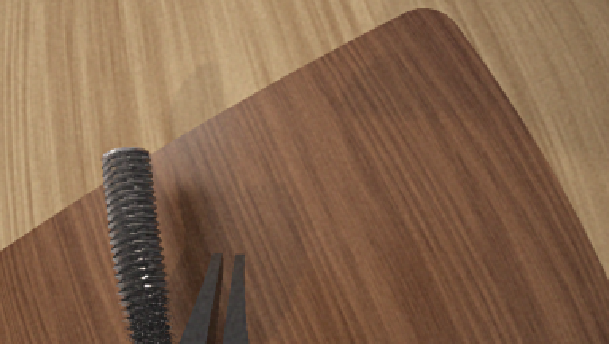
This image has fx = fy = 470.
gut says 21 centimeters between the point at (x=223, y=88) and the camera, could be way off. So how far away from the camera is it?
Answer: about 15.8 centimeters
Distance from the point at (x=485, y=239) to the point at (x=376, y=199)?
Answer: about 3.5 centimeters
